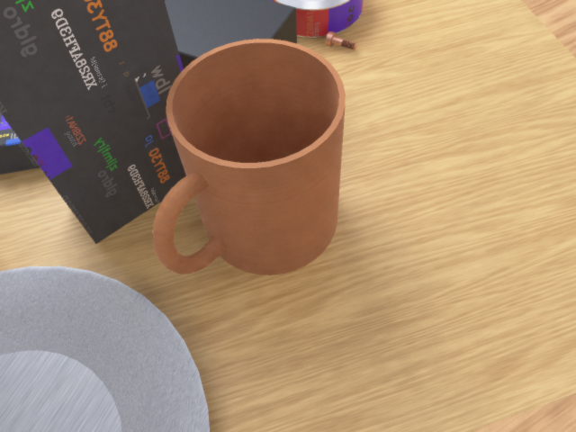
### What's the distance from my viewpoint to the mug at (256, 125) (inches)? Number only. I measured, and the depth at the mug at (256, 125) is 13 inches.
13

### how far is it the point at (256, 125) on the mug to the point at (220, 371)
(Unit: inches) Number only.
6

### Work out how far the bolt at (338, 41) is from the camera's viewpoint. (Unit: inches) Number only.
16.7

